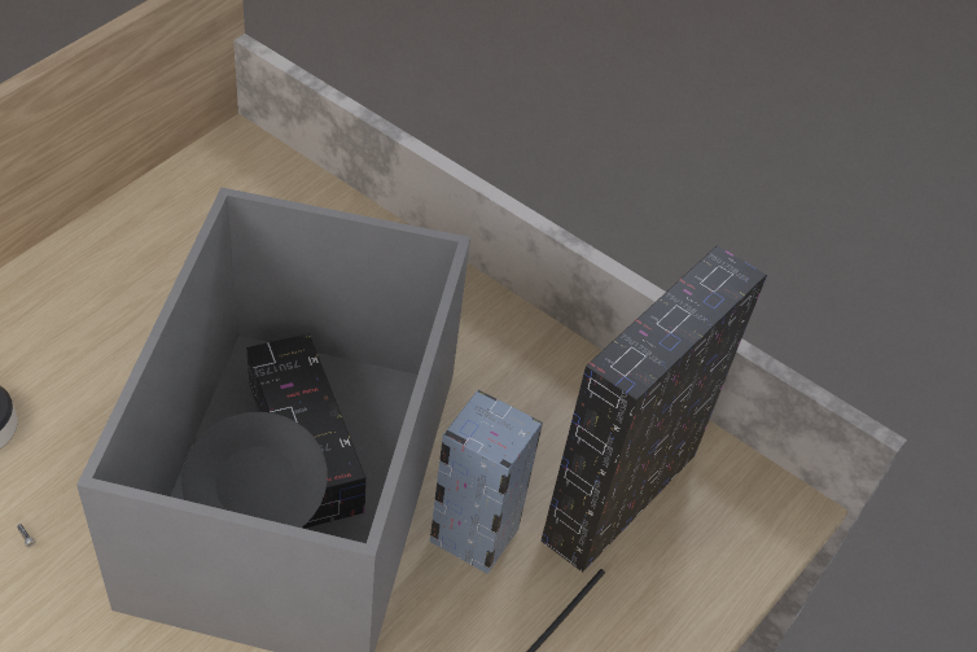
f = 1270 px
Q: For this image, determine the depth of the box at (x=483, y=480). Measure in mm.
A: 1161 mm from the camera.
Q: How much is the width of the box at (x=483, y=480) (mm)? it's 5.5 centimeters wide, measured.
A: 55 mm wide.
